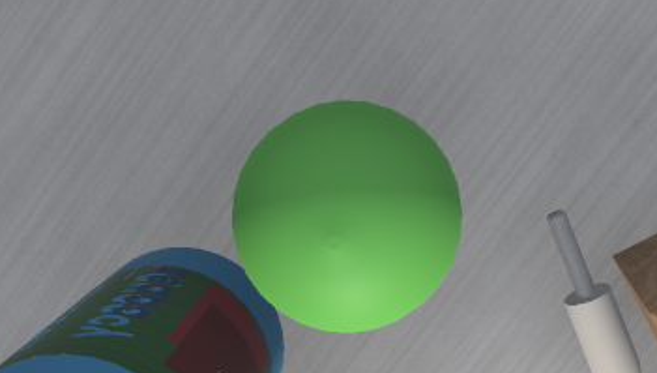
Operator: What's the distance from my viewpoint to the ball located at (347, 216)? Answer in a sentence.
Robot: The ball located at (347, 216) is at a depth of 6.4 inches.
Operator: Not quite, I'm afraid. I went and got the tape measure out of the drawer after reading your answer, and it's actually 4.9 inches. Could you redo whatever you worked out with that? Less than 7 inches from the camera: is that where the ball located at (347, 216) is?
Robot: yep
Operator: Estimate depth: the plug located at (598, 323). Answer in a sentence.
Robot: The distance from the camera to the plug located at (598, 323) is 5.8 inches.
